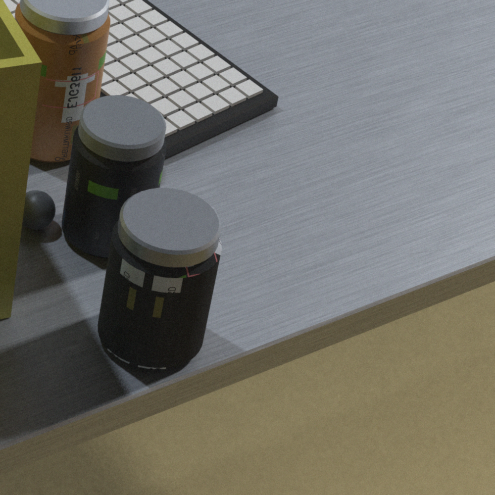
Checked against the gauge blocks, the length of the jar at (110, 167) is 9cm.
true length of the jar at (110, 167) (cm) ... 9
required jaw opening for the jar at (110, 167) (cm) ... 5
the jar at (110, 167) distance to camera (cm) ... 114
